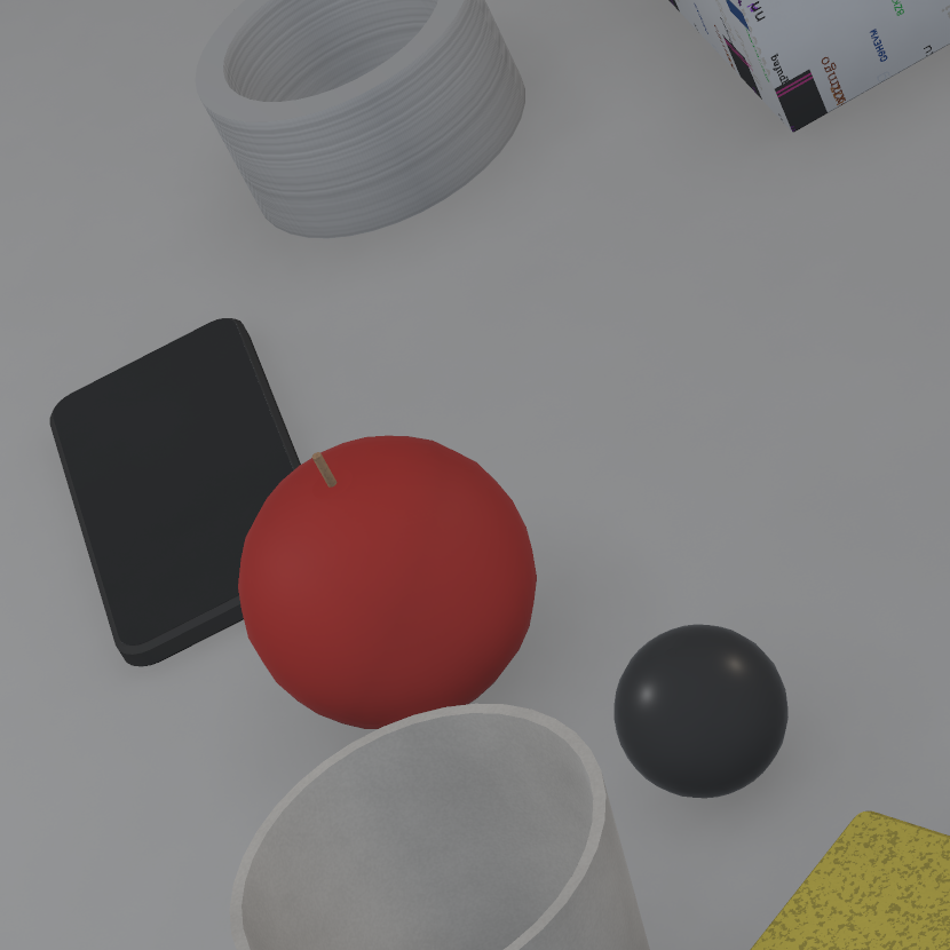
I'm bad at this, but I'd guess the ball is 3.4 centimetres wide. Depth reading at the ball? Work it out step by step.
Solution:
Actual size ~ 4.2 cm
Edge pixels: (614, 710), (786, 710)
Apparent size = 786 - 614 = 172 px
Focal length ~ 3630 px
Distance from the camera = focal length * actual size / apparent size = 3630 * 4.2 / 172 = 88.6 cm
